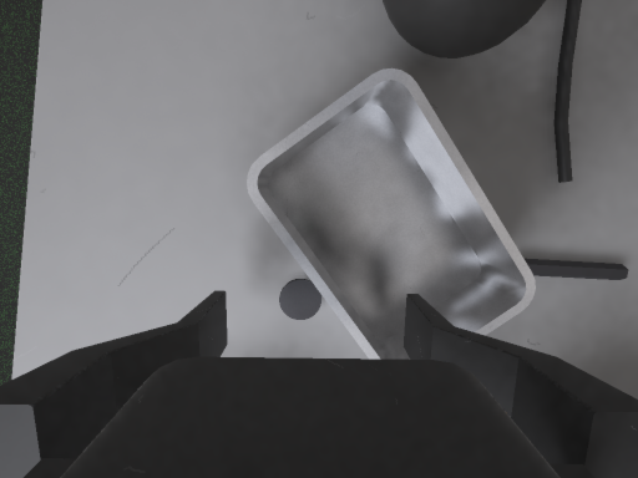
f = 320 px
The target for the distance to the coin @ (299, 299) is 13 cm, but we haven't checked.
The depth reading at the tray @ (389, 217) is 14 cm.
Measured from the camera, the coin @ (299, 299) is 15 cm away.
